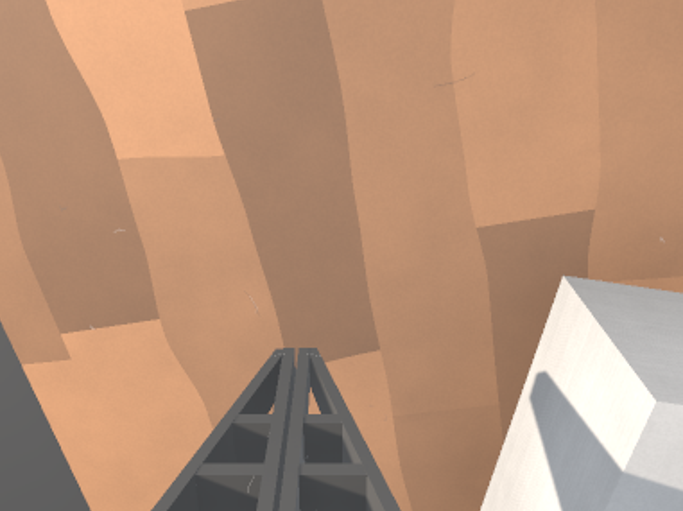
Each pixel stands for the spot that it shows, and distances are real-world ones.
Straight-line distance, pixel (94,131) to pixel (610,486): 15.5 centimeters.
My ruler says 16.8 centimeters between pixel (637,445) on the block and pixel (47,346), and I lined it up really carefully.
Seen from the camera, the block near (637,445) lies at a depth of 12.9 centimeters.
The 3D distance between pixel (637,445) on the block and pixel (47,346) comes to 16.8 centimeters.
